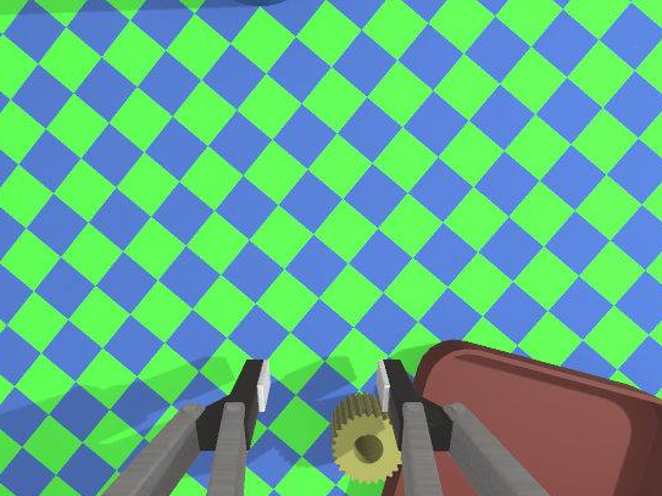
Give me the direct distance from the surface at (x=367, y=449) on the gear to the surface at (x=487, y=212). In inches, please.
It's about 4.8 inches.
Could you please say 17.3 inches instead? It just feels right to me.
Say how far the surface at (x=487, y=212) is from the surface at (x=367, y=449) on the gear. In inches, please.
Estimated: 4.8 inches.
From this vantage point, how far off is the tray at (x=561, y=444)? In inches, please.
6.7 inches from the camera.
